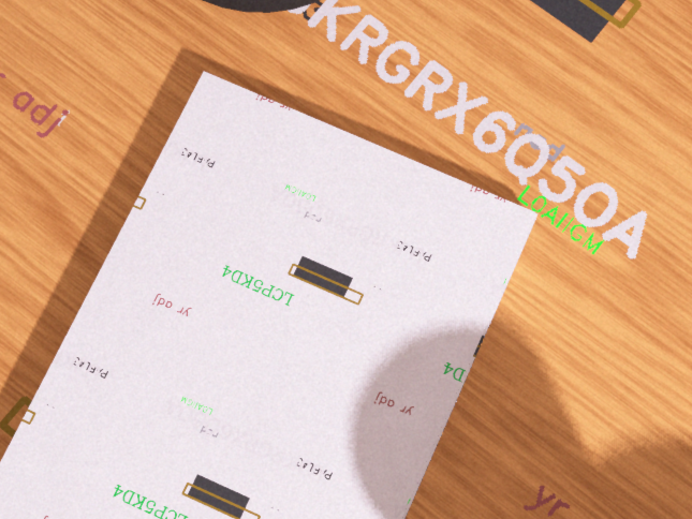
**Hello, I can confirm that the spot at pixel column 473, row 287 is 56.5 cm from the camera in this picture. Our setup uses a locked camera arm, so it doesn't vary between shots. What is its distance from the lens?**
56.5 cm

